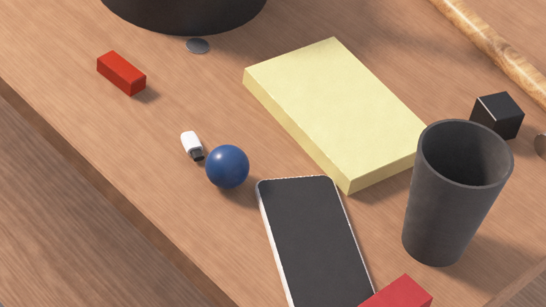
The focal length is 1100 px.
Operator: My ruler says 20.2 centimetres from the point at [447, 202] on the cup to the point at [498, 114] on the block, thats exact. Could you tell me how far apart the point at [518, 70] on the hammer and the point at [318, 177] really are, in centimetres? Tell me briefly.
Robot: 26.9 centimetres
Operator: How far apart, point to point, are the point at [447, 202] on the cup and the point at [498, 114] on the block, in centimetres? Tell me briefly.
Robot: Using the given value, 20.2 centimetres.
